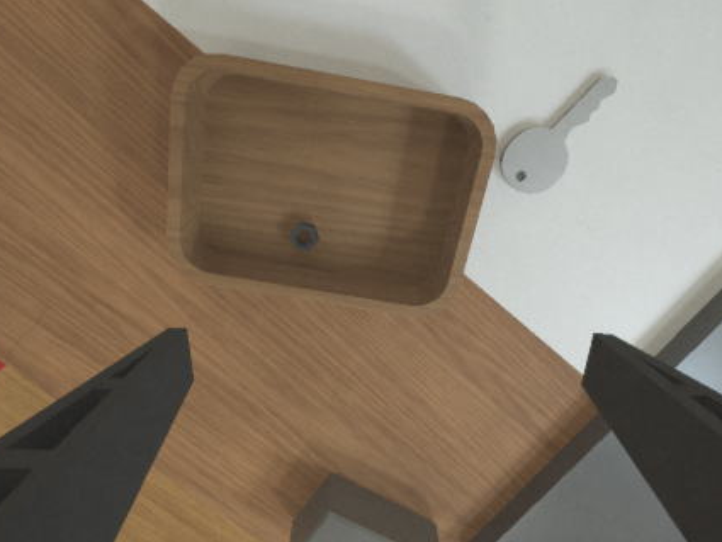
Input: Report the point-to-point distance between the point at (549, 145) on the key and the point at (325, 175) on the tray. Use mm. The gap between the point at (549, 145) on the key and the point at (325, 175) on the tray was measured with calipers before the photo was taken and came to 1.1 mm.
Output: 1.1 mm can't be right. It looks like about 84 mm.
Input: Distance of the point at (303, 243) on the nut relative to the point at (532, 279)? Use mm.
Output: Around 96 mm.
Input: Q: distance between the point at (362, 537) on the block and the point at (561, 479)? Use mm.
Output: It comes to 95 mm.
